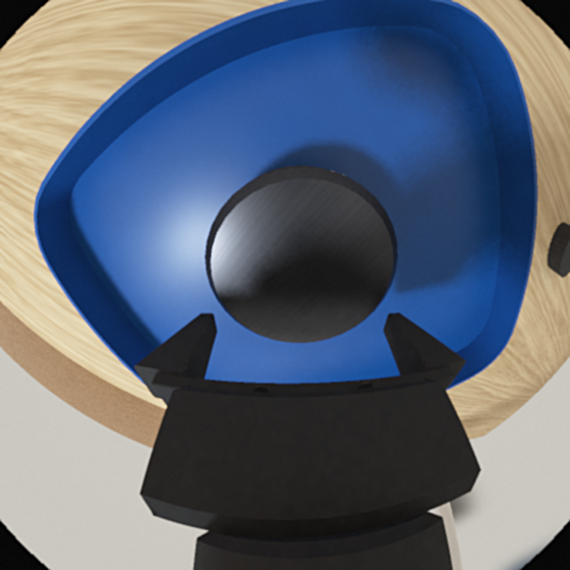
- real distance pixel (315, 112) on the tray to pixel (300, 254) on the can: 2.8 inches.
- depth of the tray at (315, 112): 3.4 inches.
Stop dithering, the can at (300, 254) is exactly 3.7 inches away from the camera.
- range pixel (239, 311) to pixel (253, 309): 0.3 inches.
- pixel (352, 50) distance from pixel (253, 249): 4.8 inches.
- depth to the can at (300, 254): 3.7 inches.
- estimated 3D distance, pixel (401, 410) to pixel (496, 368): 13.2 inches.
